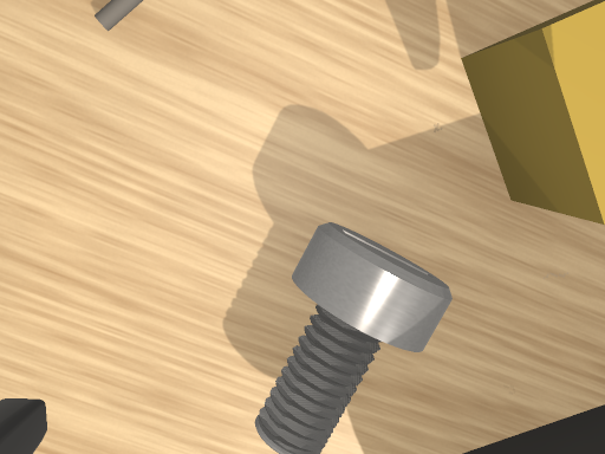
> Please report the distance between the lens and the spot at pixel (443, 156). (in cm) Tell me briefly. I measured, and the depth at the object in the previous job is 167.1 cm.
The depth of the spot at pixel (443, 156) is 15.4 cm.
